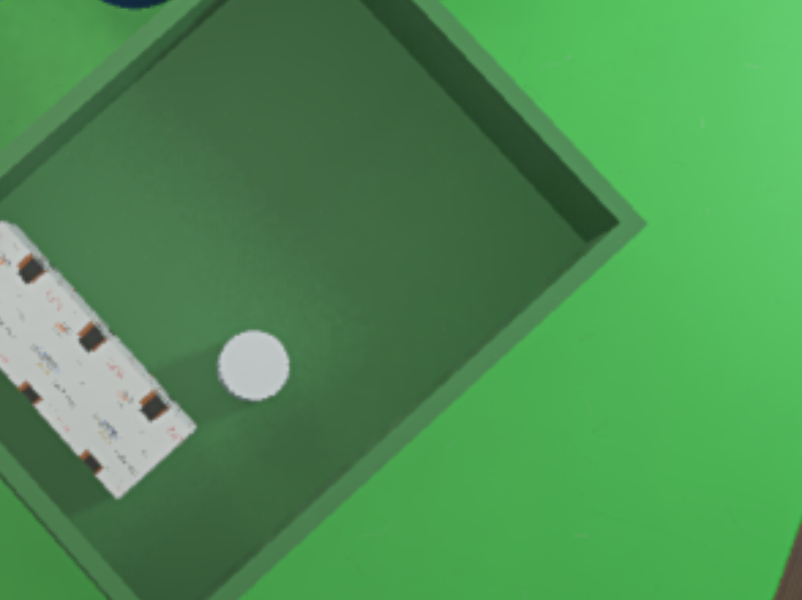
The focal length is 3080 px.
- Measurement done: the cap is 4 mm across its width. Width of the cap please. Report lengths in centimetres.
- That 4 mm doesn't fit this picture. I'd estimate 4 centimeters.
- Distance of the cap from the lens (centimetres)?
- Roughly 197 centimeters
